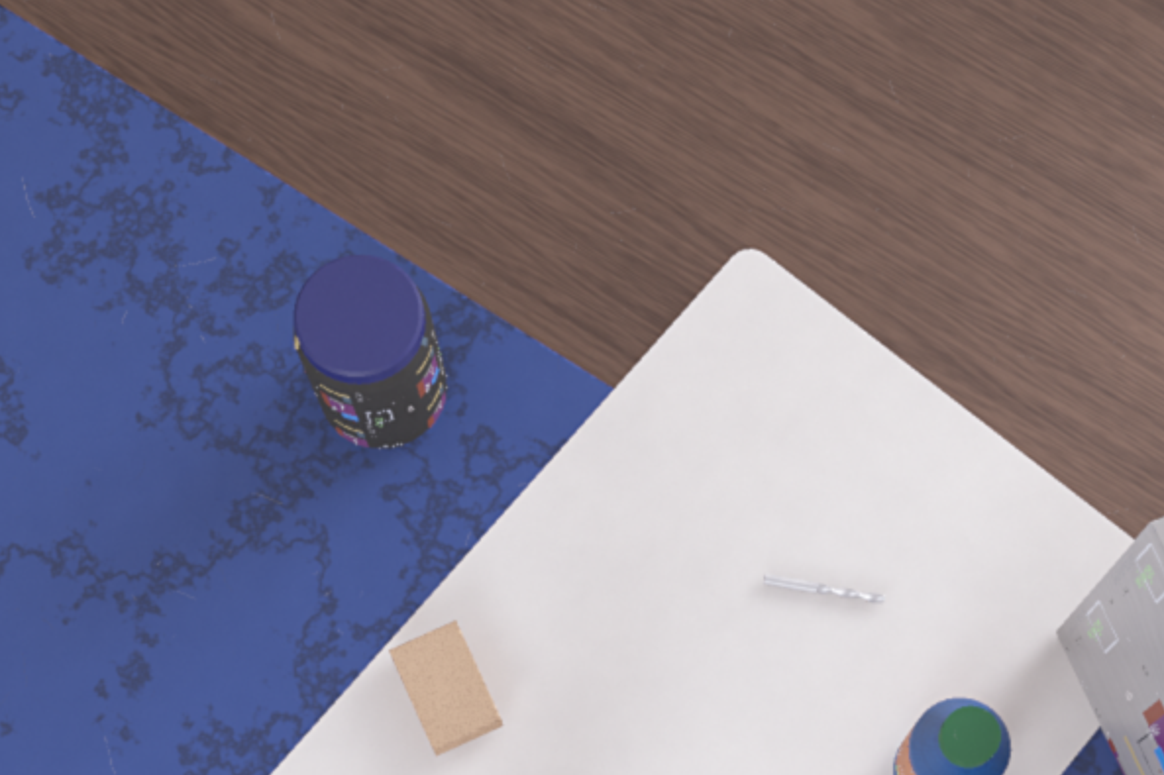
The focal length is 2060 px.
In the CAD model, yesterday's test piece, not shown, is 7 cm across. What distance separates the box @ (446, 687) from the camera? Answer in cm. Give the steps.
Actual size ≈ 4.0 cm
Endpoints: (413, 702), (480, 672)
Apparent size = sqrt((480 - 413)^2 + (702 - 672)^2) = 73 px
Distance = focal length * actual size / apparent size = 2060 * 4.0 / 73 = 112.9 cm
